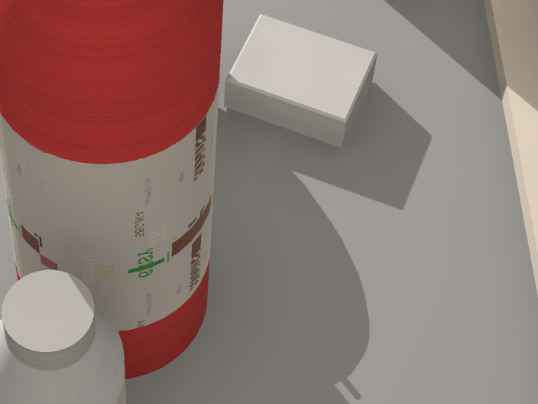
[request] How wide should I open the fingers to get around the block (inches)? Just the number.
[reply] 2.3
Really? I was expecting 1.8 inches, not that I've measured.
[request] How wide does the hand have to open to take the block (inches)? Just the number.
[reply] 2.3
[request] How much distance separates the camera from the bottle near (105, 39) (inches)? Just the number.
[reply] 17.5
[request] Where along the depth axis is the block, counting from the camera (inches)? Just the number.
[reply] 26.2
